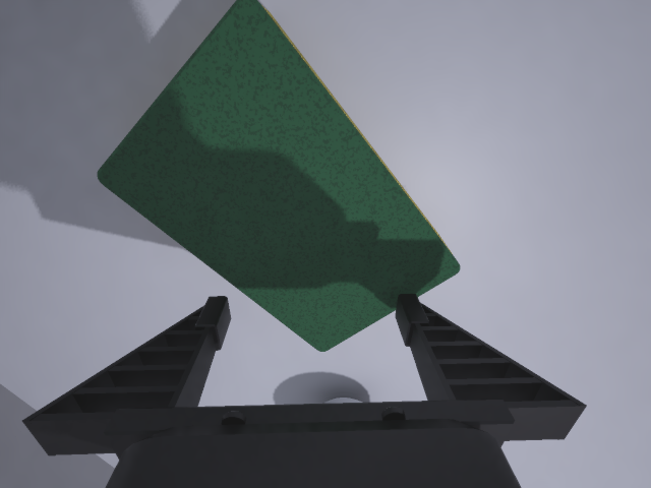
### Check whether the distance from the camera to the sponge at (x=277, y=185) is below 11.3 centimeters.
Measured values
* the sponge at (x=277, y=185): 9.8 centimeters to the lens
yes

